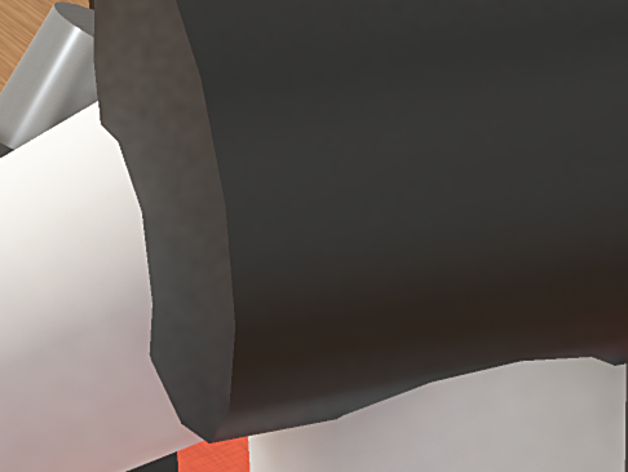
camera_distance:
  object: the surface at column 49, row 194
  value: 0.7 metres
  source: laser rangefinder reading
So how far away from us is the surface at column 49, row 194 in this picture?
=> The stated value is 0.7 metres.
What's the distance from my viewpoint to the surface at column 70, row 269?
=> The depth is 0.69 metres.
